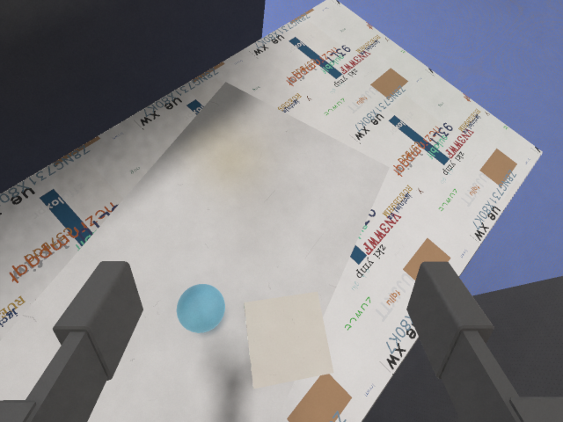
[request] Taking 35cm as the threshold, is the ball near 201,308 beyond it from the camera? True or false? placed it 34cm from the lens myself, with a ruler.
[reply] false
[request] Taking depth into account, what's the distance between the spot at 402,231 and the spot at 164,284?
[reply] 34cm
